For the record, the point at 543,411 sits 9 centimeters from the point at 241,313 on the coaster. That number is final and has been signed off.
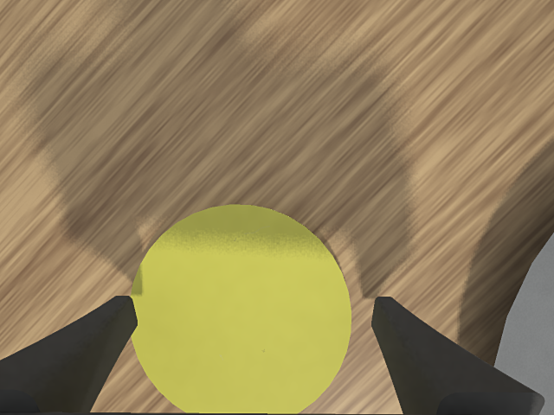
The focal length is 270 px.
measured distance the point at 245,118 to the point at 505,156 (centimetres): 8
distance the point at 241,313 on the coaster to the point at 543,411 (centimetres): 9
